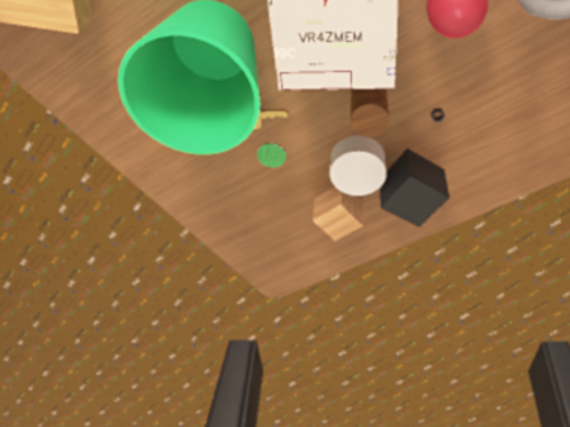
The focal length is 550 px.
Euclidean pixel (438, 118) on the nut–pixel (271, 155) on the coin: 5.6 in
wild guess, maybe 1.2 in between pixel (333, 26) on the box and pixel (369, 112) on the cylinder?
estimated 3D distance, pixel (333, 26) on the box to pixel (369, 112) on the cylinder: 3.4 in
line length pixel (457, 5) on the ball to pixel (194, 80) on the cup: 7.7 in
